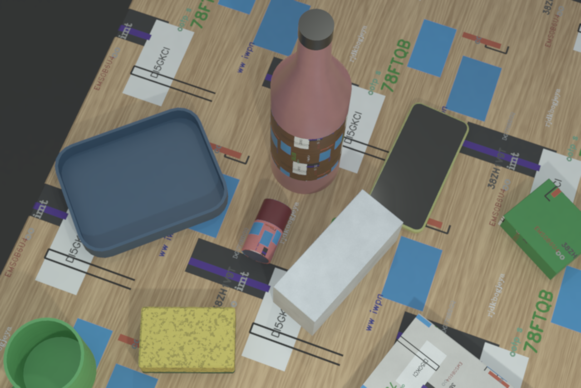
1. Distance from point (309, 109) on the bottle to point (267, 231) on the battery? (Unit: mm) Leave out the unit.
184
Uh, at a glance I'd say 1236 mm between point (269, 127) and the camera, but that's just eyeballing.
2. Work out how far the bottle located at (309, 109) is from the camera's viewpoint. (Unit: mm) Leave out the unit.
943
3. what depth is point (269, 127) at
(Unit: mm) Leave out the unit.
1156
